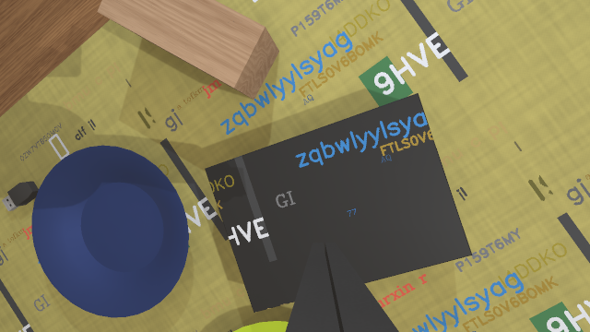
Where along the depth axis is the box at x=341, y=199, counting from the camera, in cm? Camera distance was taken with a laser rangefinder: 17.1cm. The camera is 17.1cm from the box at x=341, y=199.
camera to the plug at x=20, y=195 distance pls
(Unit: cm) The camera is 22.8cm from the plug at x=20, y=195.
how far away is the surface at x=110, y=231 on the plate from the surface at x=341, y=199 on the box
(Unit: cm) Straight line: 17.8cm.
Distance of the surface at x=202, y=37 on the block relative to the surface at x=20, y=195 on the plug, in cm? I get 19.6cm.
